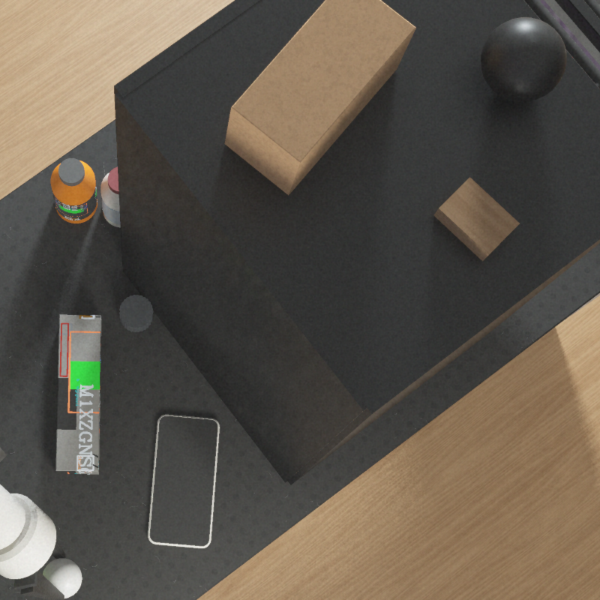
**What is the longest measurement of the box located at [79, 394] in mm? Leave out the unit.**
188

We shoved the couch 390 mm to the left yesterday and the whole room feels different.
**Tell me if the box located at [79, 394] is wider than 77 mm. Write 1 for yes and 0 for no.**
0

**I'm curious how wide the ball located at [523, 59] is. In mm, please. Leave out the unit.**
65

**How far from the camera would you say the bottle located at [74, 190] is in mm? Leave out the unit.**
1753

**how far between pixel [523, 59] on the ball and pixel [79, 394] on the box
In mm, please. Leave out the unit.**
779

